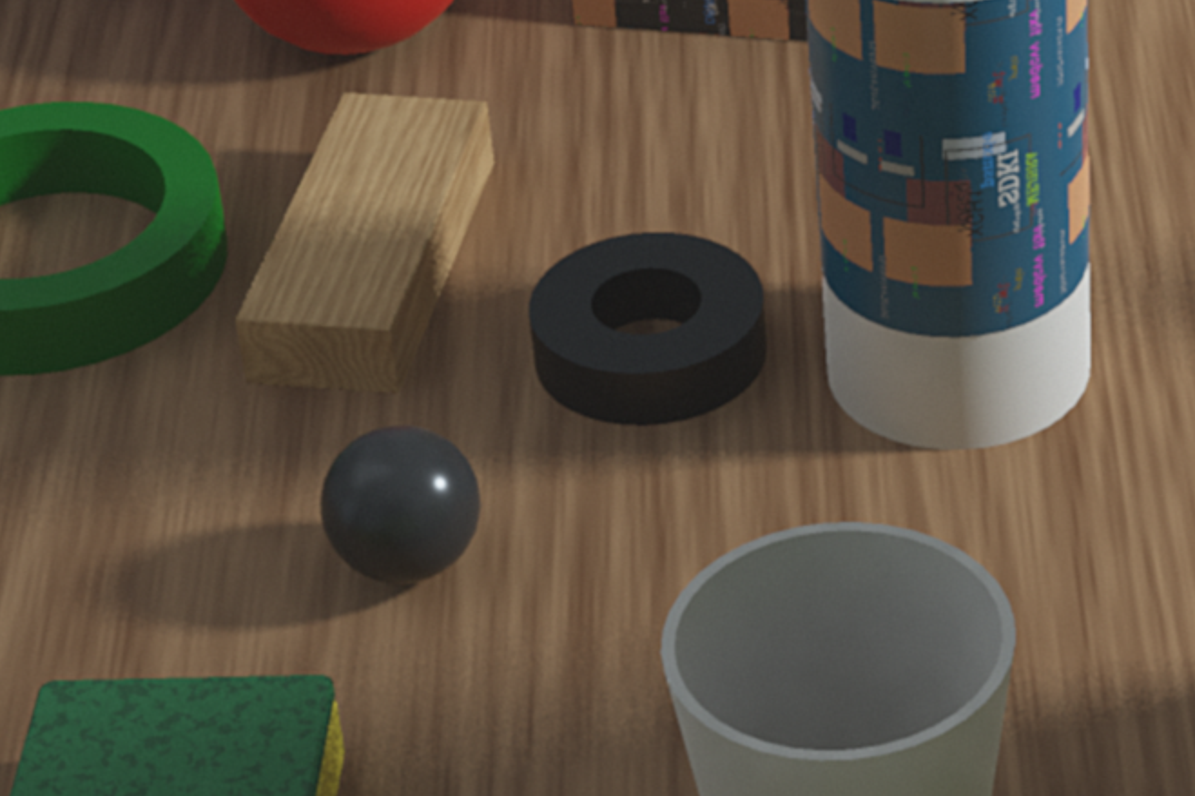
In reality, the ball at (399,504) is 42 mm wide.
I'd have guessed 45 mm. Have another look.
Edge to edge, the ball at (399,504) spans 42 mm.
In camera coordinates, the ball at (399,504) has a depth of 1042 mm.
